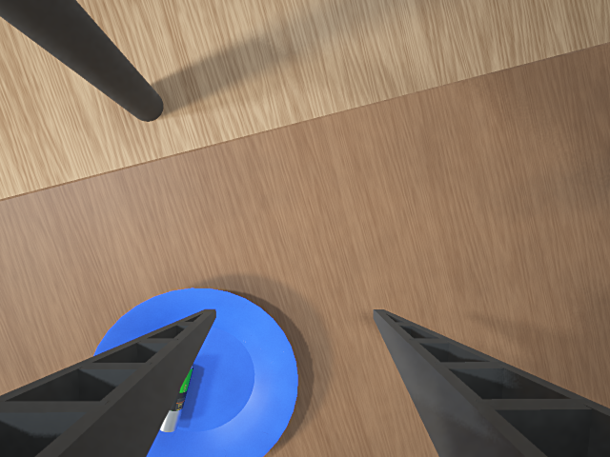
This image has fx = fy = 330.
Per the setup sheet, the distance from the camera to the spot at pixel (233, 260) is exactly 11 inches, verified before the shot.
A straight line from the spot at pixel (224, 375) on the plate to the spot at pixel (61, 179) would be 37 inches long.
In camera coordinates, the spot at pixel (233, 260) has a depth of 11 inches.
